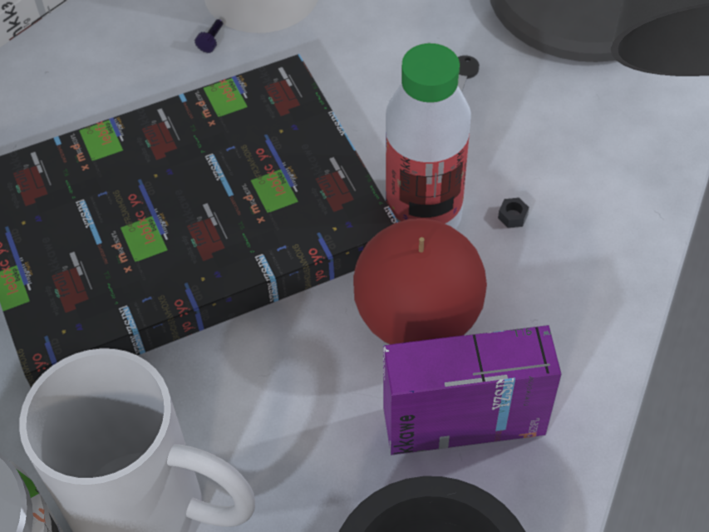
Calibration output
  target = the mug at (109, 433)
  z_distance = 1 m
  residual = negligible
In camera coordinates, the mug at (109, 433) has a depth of 1 m.
